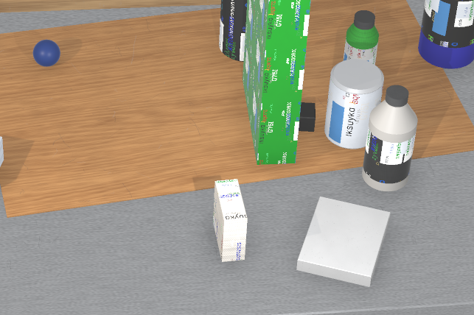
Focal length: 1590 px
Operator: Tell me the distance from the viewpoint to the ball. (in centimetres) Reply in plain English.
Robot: 231 centimeters from the camera.
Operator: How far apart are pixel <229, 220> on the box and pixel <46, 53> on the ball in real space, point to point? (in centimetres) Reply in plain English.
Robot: It's about 46 centimeters.
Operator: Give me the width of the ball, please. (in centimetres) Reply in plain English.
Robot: About 4 centimeters.
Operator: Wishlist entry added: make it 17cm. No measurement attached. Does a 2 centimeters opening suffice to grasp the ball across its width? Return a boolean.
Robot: false
